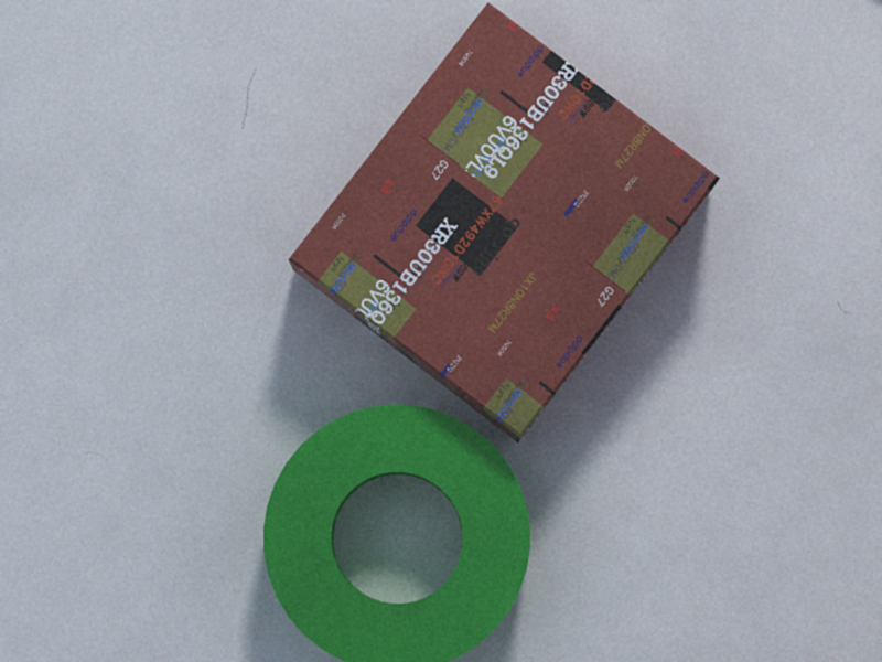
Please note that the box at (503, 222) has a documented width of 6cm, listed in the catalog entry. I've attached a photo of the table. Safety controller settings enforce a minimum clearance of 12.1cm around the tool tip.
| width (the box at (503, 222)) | 6cm. |
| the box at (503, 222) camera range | 62.7cm. |
